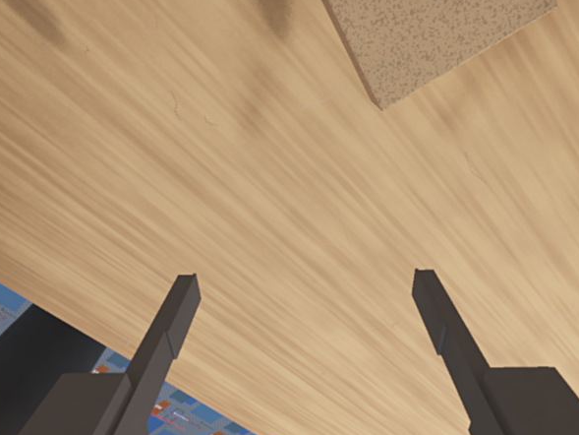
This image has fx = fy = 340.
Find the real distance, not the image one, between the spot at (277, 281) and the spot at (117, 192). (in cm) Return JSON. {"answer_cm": 9.8}
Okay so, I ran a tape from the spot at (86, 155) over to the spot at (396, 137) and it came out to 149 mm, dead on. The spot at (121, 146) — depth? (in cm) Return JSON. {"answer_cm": 16.8}
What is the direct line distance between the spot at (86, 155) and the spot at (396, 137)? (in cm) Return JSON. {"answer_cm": 14.9}
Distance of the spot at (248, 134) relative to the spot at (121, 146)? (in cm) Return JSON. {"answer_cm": 6.1}
